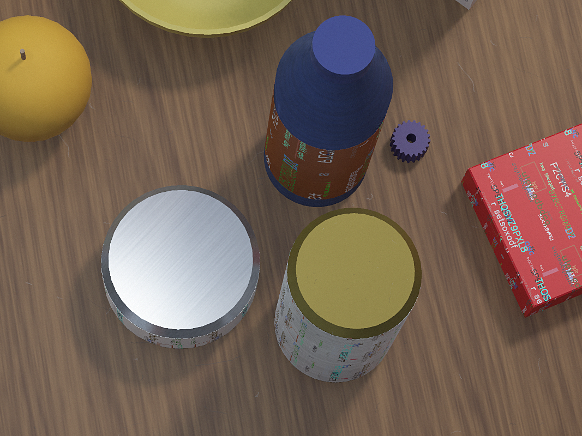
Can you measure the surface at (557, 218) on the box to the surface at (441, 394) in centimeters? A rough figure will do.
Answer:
Around 12 cm
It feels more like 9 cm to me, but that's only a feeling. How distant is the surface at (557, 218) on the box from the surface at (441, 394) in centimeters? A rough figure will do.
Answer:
Around 12 cm
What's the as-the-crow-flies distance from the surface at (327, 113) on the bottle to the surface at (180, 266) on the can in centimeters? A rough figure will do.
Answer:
Around 13 cm
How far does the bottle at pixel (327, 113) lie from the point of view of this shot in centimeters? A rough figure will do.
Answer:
Around 87 cm
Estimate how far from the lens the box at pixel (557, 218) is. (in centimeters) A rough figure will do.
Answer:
Around 97 cm
